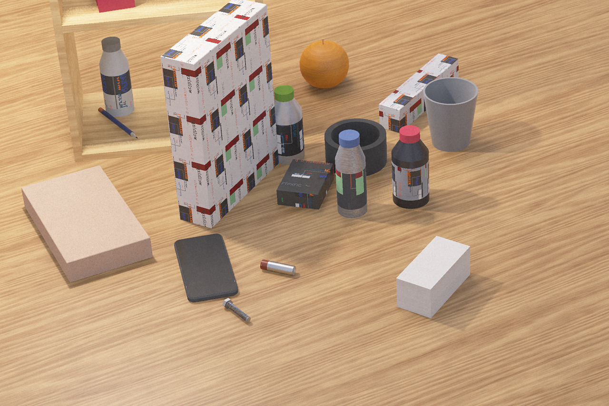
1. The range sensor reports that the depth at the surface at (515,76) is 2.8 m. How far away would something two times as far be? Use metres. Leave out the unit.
5.6
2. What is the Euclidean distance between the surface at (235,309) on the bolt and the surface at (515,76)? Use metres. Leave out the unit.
0.79
